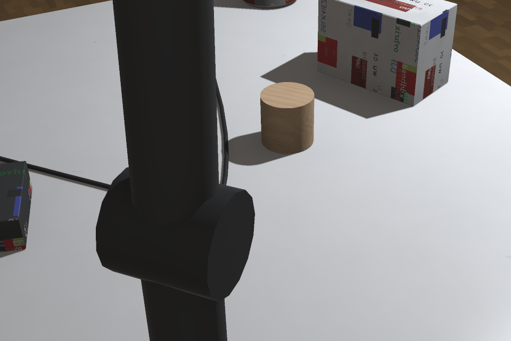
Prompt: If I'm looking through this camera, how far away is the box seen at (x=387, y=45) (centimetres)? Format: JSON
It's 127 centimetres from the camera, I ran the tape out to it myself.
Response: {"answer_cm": 127}

